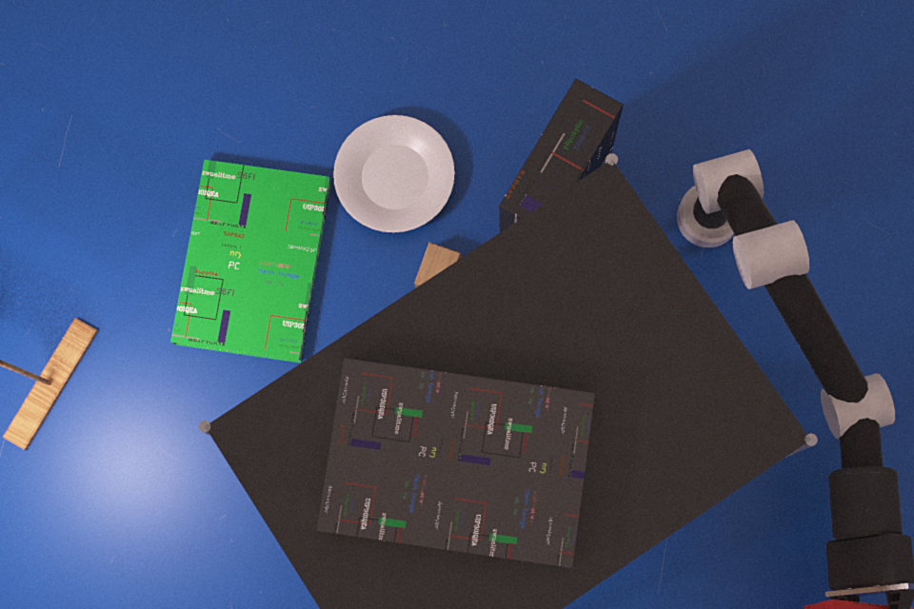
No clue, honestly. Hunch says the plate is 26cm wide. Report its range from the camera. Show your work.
Real size ≈ 14.1 cm
Endpoints: (333, 173), (453, 173)
Size in pixels = 453 − 333 = 120 px
Focal length ≈ 1500 px
Distance = focal length × real size ÷ size in pixels = 1500 × 14.1 ÷ 120 = 176.2 cm
